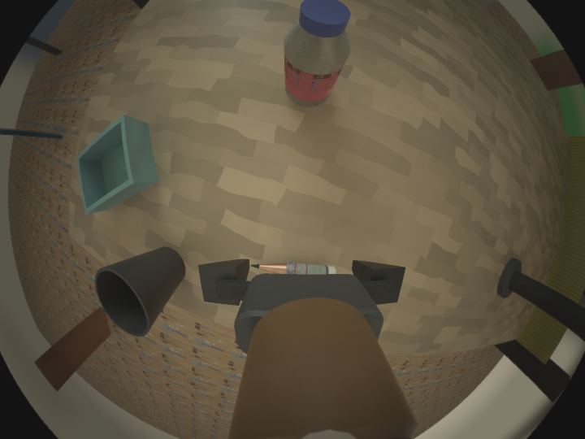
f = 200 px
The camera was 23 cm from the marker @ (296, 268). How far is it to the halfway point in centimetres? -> 11.5 centimetres.
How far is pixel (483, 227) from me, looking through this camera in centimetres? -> 24.8 centimetres.
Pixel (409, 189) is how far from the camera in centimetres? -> 23.4 centimetres.
